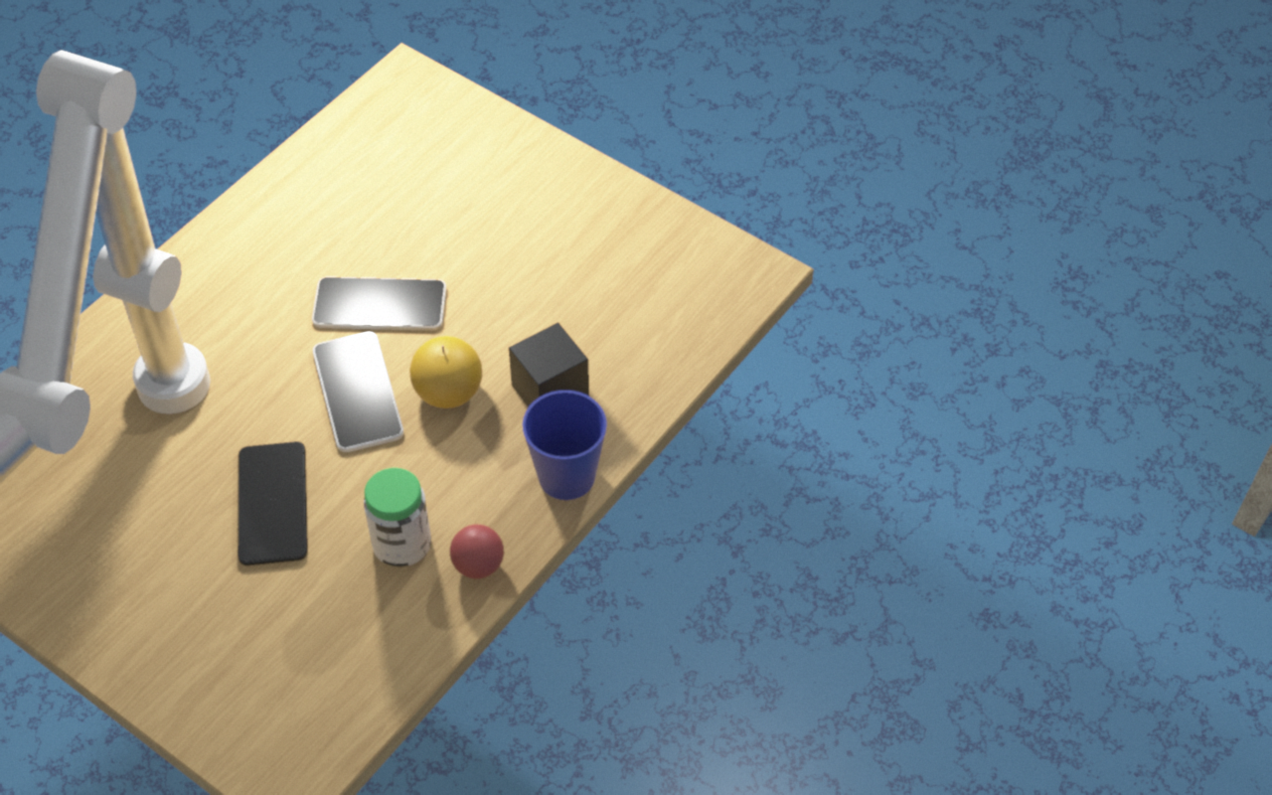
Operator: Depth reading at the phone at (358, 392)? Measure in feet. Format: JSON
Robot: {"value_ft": 6.8}
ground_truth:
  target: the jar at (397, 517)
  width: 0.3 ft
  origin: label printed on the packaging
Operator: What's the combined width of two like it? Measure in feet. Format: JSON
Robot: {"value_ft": 0.6}
